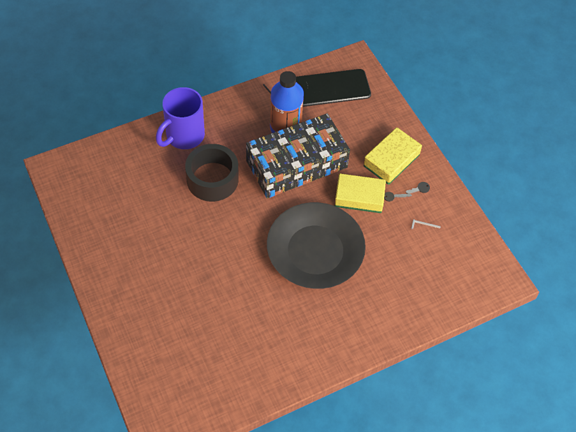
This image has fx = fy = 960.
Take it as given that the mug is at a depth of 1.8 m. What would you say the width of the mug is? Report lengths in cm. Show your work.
Depth = 180.0 cm (your figure)
Opposite edges: (164, 115), (203, 120)
Span in the image = √((203 - 164)² + (120 - 115)²) = 39 px
True span = depth · span in the image / focal length = 180.0 · 39 / 960 = 7.3 cm
